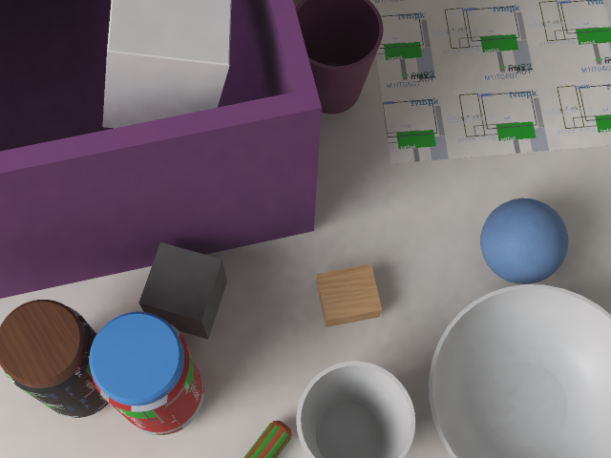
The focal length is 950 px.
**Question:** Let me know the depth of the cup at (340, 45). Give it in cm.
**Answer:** 79.9 cm.

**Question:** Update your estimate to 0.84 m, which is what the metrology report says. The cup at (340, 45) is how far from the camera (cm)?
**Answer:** 84 cm.

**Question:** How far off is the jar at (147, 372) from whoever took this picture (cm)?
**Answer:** 62.5 cm.

